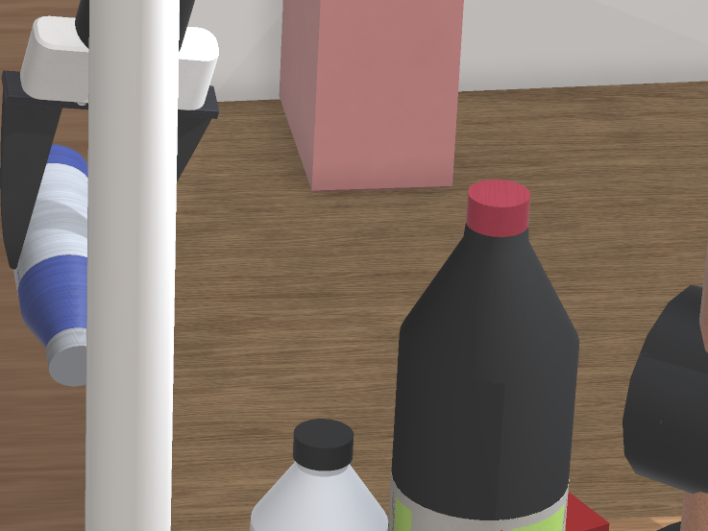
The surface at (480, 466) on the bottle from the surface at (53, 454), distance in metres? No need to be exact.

1.6 m

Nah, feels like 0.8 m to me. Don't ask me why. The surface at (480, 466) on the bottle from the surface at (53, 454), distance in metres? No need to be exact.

1.6 m

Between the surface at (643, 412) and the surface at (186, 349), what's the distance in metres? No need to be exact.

2.2 m

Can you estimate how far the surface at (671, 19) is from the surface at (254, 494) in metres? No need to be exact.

1.1 m

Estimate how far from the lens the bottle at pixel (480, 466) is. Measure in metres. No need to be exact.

2.2 m

